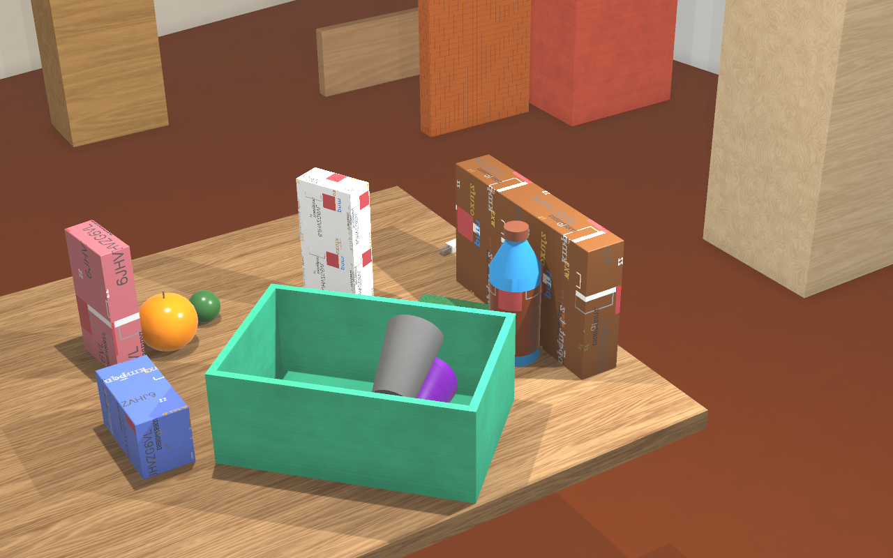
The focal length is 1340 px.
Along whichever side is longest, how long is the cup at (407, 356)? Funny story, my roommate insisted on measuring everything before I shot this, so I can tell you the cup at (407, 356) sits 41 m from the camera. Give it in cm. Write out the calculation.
41 m can't be right, so I'll go by the picture.
Distance ≈ 146.7 cm
Edges: (400, 395), (418, 317)
Size in the image = √((418 − 400)² + (395 − 317)²) = 80 px
True size = distance × size in the image ÷ focal length = 146.7 × 80 ÷ 1340 = 8.8 cm
